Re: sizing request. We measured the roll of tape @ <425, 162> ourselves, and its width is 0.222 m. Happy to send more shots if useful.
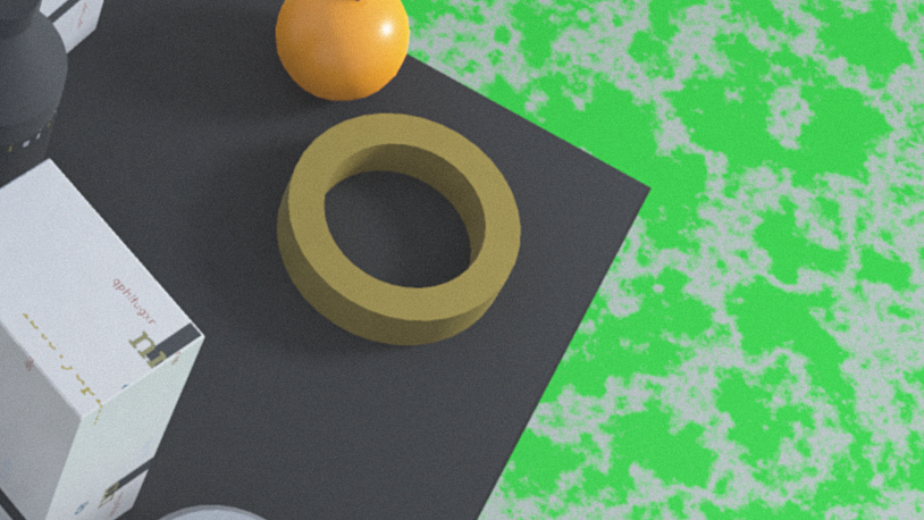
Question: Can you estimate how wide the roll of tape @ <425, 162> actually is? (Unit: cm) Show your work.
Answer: True size = 22.2 cm (given)
There's nothing to calculate: the width is 22.2 cm.
